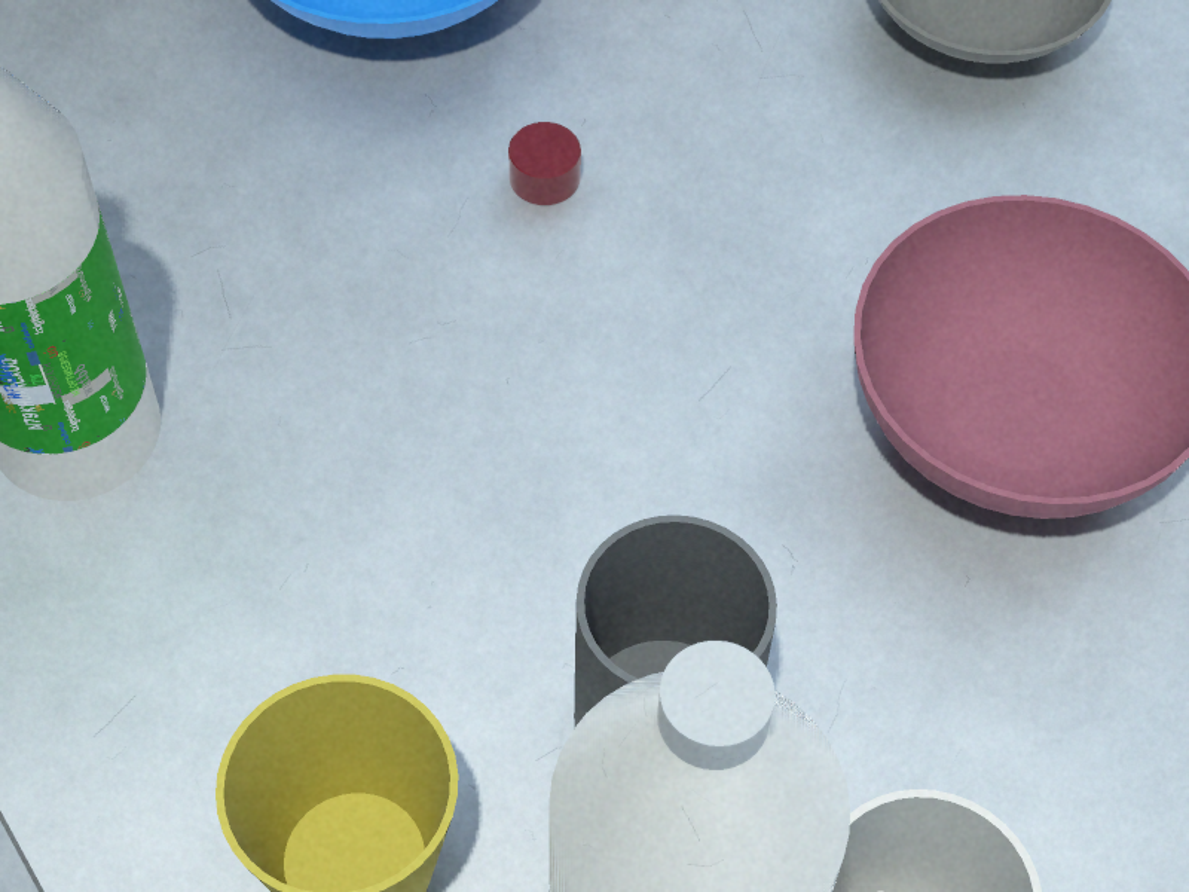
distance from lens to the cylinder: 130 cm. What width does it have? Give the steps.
Depth ≈ 130.0 cm (your figure)
Endpoints: (509, 163), (580, 163)
Apparent size = 580 - 509 = 71 px
Focal length ≈ 2110 px
Physical size = depth × apparent size / focal length = 130.0 × 71 / 2110 = 4.4 cm
